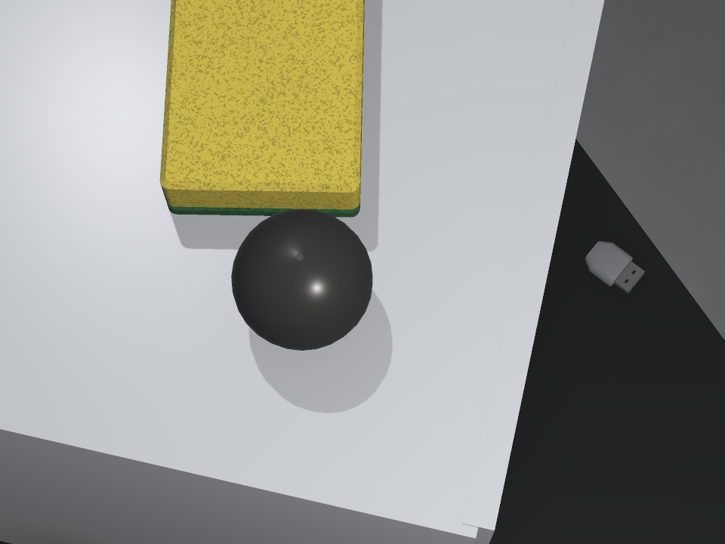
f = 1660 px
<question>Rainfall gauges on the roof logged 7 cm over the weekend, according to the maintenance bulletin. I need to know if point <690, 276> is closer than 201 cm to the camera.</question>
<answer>Yes.</answer>
